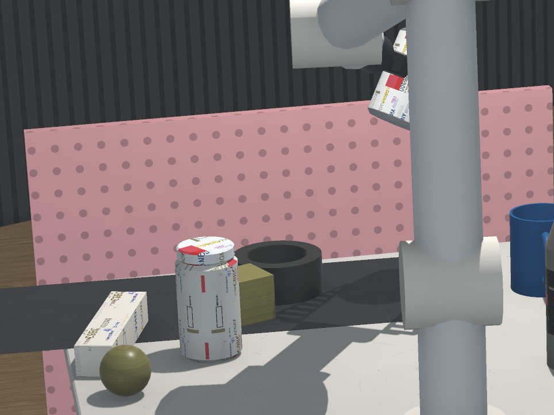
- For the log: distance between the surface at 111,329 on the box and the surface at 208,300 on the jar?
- A straight line from the surface at 111,329 on the box to the surface at 208,300 on the jar would be 0.4 ft long.
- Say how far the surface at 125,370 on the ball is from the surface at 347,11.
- The vector from the surface at 125,370 on the ball to the surface at 347,11 has a length of 1.5 ft.
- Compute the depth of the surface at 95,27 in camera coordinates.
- The surface at 95,27 sits 19.9 ft from the camera.
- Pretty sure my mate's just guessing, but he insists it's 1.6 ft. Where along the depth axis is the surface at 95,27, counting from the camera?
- Seen from the camera, the surface at 95,27 lies at a depth of 19.9 ft.
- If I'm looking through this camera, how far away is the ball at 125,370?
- The camera sees the ball at 125,370 at a depth of 7.8 ft.
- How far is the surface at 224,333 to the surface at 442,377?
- From the surface at 224,333 to the surface at 442,377 it is 1.3 ft.
